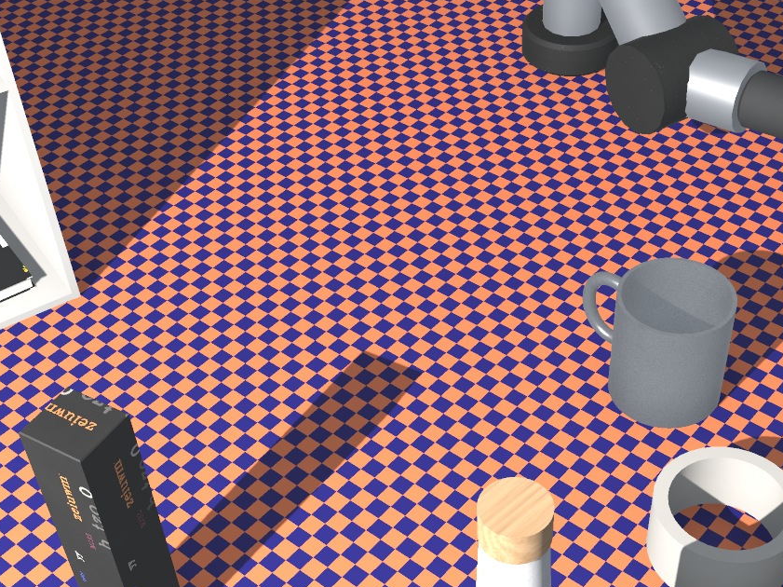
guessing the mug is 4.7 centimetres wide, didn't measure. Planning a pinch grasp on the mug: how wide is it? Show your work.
Depth ≈ 88.2 cm
Edge pixels: (611, 356), (732, 328)
Size in pixels = √((732 − 611)² + (356 − 328)²) = 124 px
Focal length ≈ 1260 px
True size = depth × size in pixels / focal length = 88.2 × 124 / 1260 = 8.7 cm
